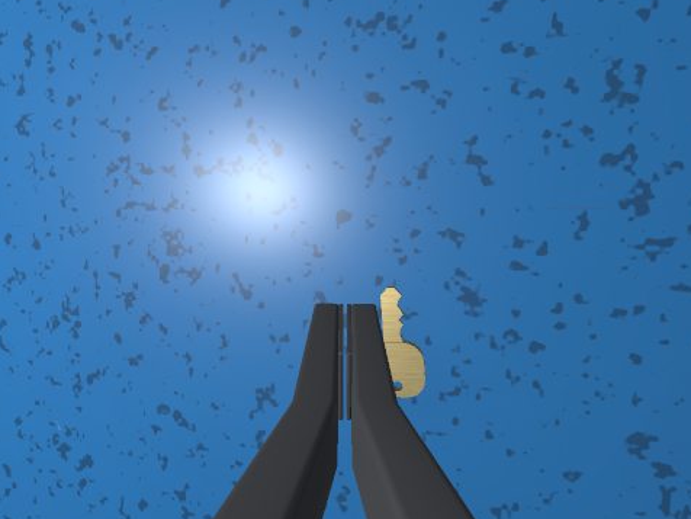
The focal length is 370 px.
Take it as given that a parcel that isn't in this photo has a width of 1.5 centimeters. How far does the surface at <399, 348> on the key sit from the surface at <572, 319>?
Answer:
6.1 centimeters.
